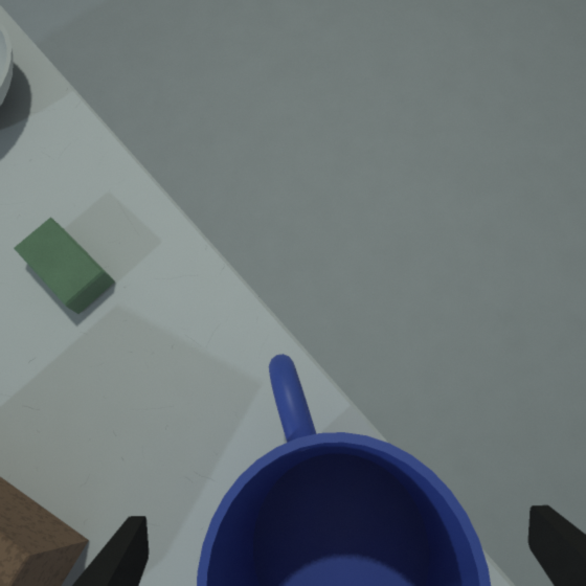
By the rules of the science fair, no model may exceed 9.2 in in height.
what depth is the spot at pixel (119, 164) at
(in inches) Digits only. 11.7
